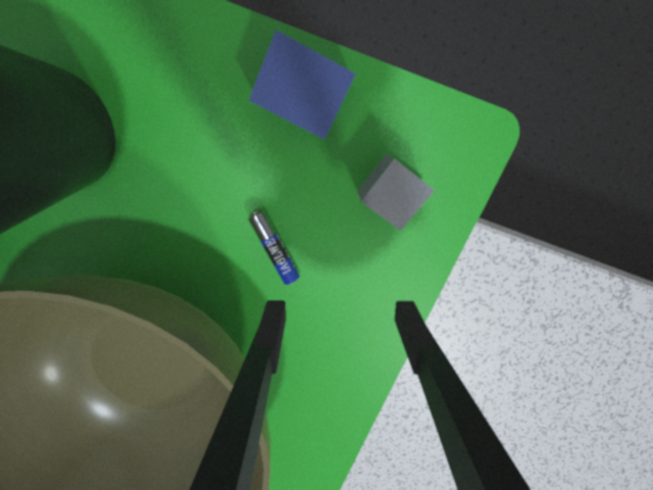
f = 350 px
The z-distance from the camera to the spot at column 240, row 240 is 20.2 cm.
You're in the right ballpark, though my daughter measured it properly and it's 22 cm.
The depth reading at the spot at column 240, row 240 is 22 cm.
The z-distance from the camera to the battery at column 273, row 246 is 20.9 cm.
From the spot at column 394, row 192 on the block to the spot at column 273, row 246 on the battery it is 7.8 cm.
